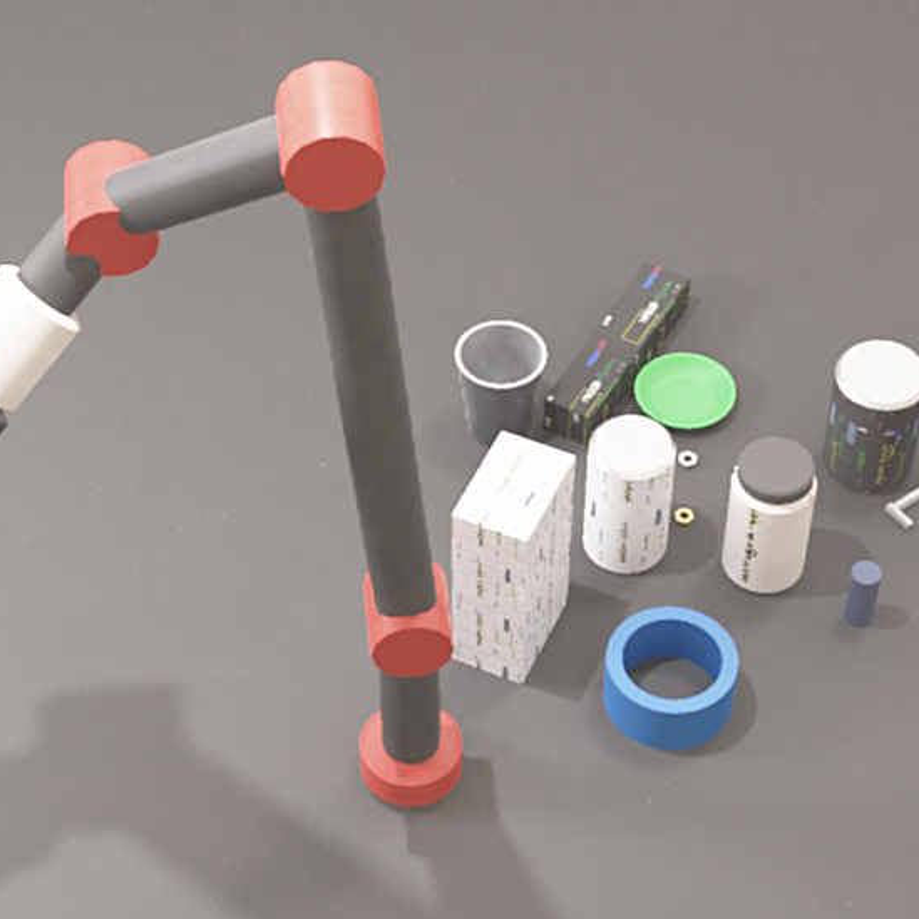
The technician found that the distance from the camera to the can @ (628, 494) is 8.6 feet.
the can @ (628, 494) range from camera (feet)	8.6
